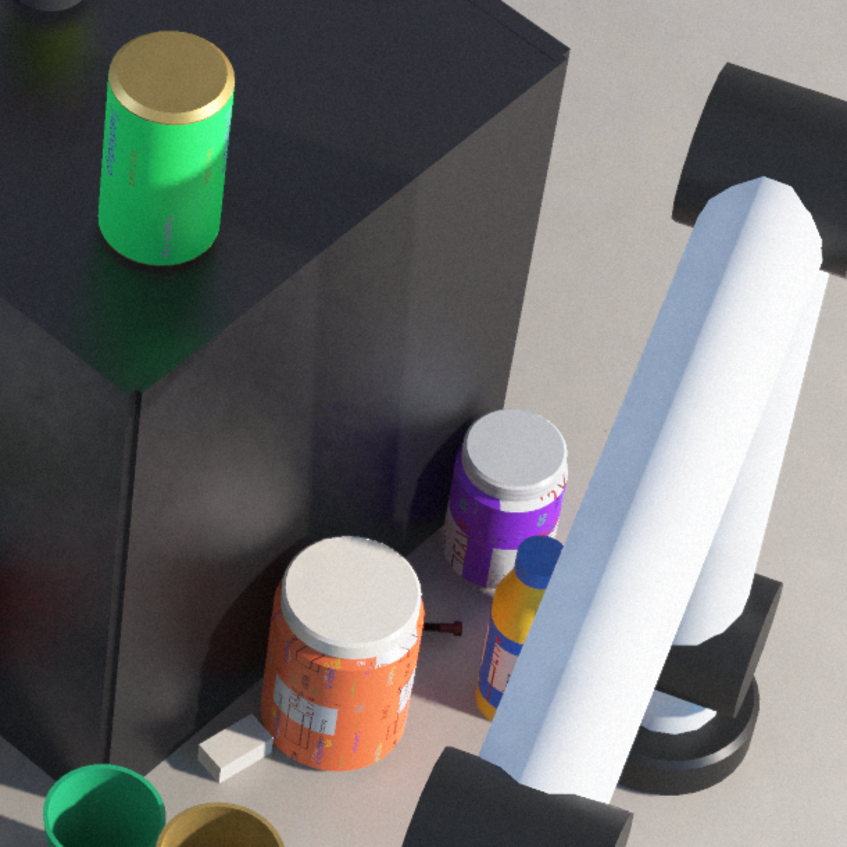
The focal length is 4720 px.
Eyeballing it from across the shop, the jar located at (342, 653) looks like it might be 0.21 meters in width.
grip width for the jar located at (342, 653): 0.09 meters
